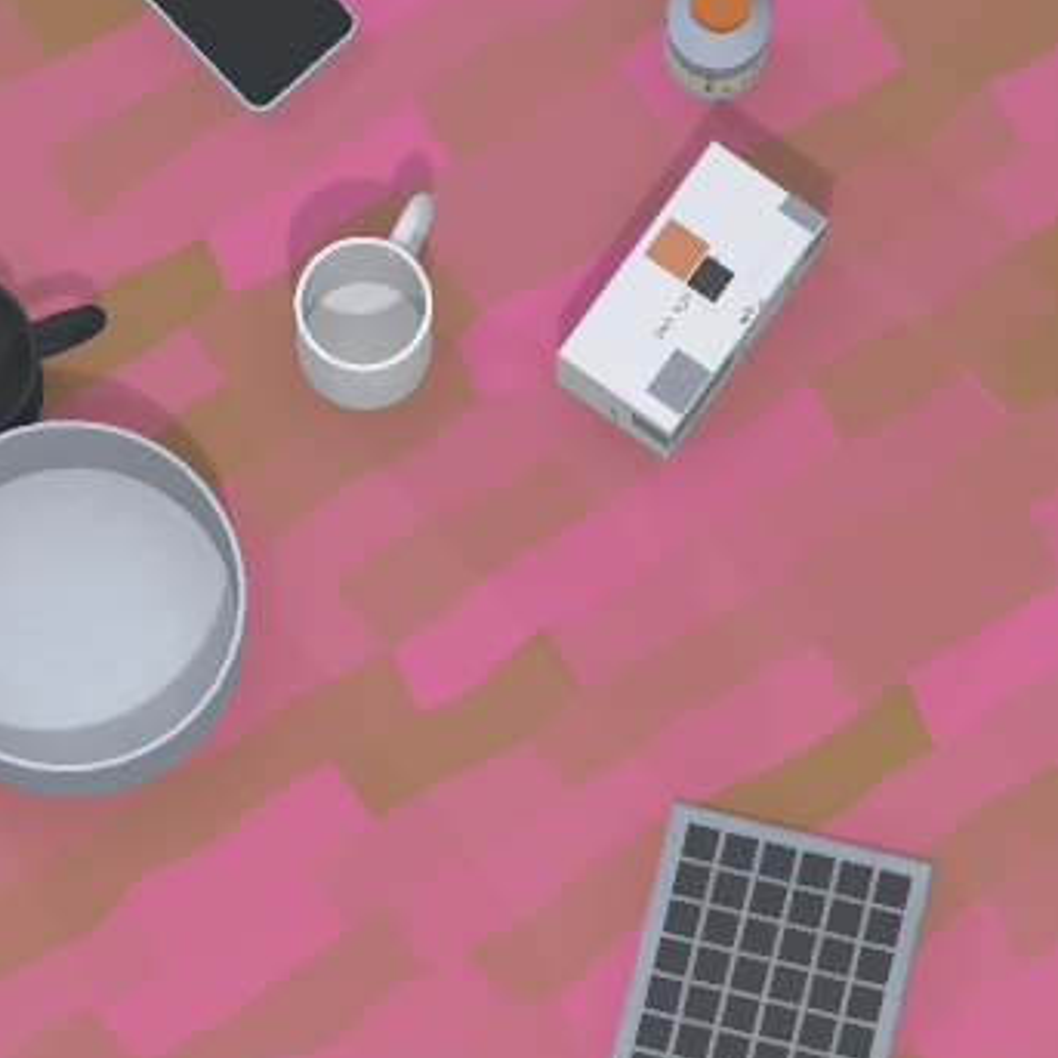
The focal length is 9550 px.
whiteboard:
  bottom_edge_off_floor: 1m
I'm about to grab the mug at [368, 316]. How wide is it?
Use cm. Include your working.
Distance ≈ 465.1 cm
Endpoints: (297, 300), (430, 303)
Apparent size = √((430 − 297)² + (303 − 300)²) = 133 px
True size = distance × apparent size ÷ focal length = 465.1 × 133 ÷ 9550 = 6.5 cm
